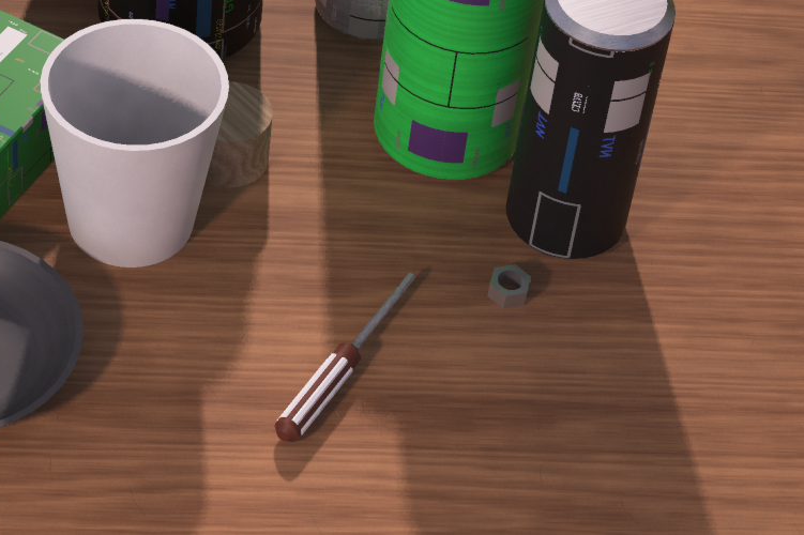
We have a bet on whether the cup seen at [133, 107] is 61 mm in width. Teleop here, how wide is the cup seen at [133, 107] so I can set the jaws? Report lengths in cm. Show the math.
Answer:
Depth ≈ 97.7 cm
Opposite edges: (55, 157), (220, 125)
Size in the image = √((220 - 55)² + (157 - 125)²) = 168 px
Focal length ≈ 2450 px
Real size = depth · size in the image / focal length = 97.7 · 168 / 2450 = 6.7 cm
